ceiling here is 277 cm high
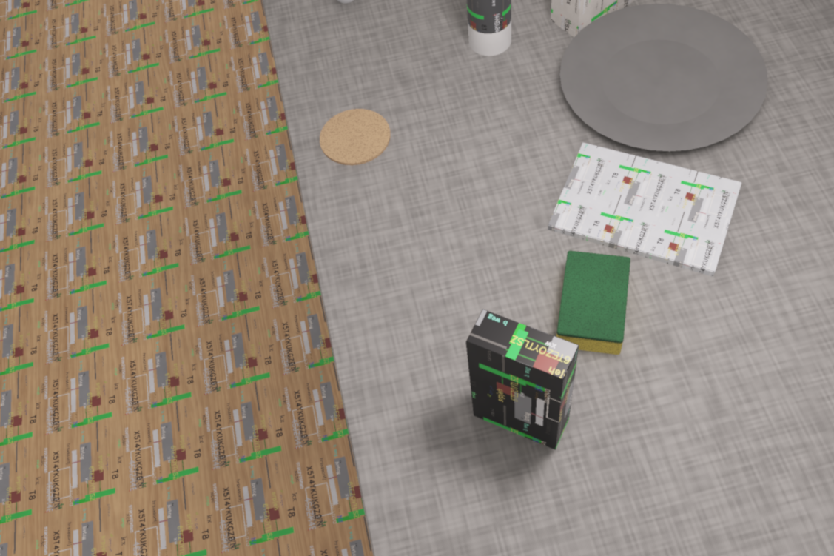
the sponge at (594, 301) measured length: 11.4 cm
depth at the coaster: 114.2 cm
